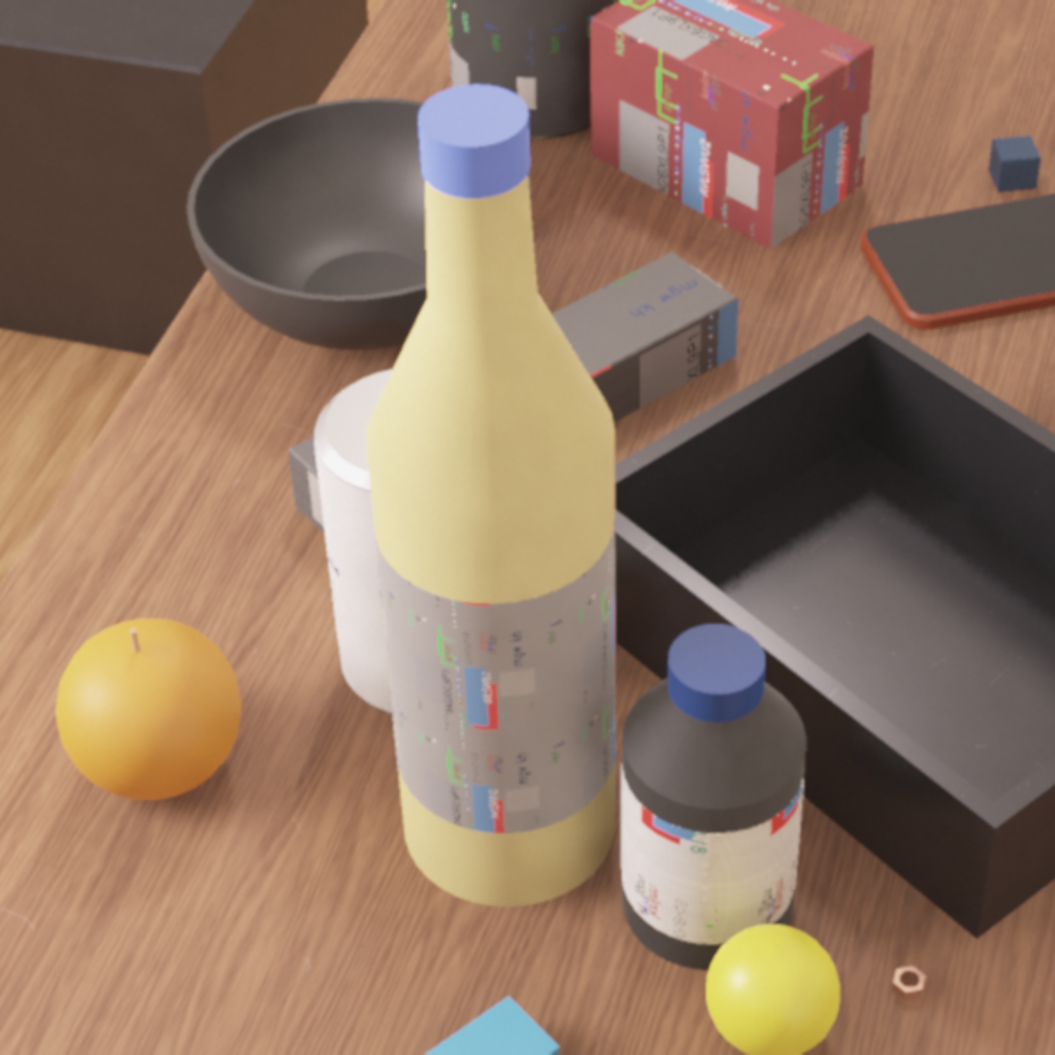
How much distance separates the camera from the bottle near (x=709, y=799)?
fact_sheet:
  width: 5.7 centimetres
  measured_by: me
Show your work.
Actual size ≈ 5.7 cm (as stated)
Edges: (623, 797), (800, 797)
Size in the image = 800 - 623 = 177 px
Focal length ≈ 2390 px
Depth = focal length · actual size / size in the image = 2390 · 5.7 / 177 = 77.0 cm
